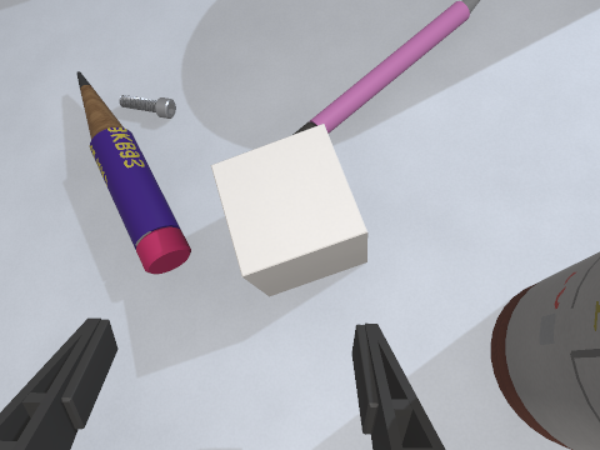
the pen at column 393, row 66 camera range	16 cm
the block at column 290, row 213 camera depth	11 cm
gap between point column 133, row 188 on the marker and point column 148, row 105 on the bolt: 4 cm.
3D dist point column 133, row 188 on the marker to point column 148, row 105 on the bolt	4 cm
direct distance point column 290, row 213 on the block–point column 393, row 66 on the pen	7 cm
